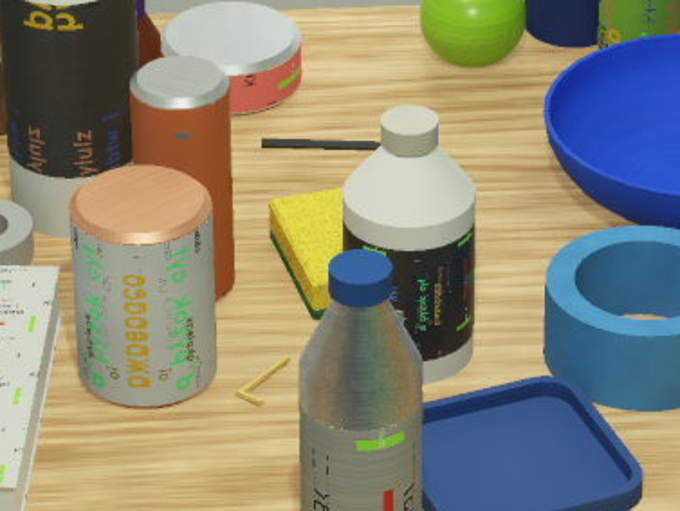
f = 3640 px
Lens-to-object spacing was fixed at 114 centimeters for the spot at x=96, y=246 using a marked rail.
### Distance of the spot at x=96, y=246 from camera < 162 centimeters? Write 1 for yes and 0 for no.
1

